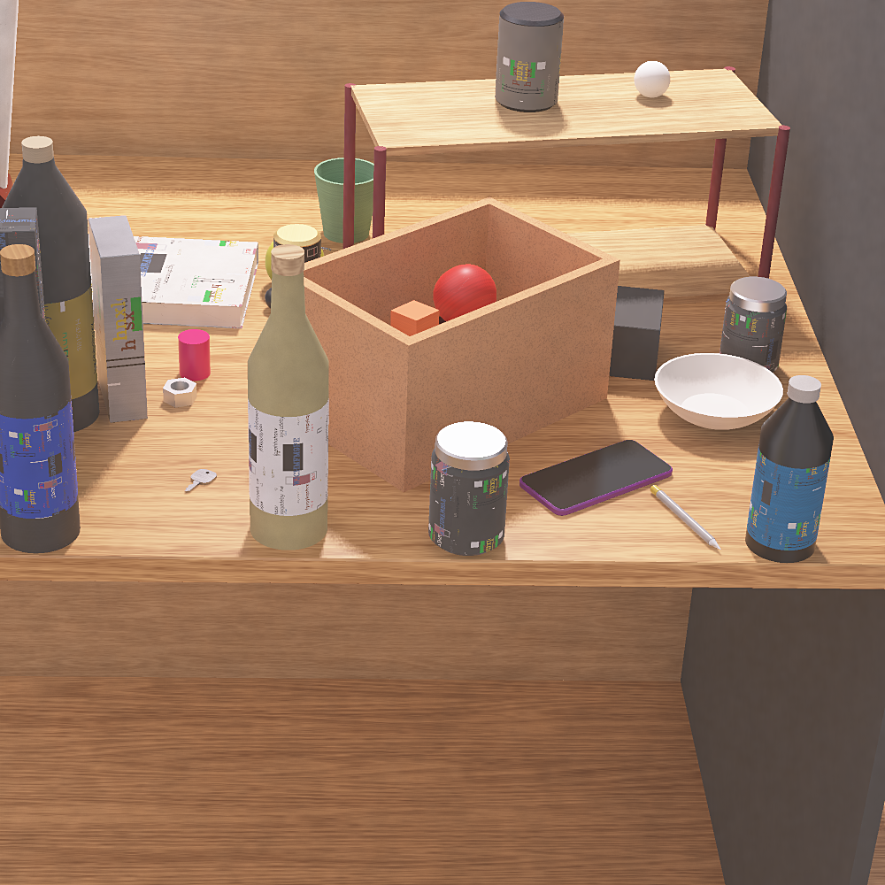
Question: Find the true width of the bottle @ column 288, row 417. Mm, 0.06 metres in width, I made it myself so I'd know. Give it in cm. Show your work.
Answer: Physical span = 6.0 cm (your figure)
There's nothing to calculate: the width is 6.0 cm.
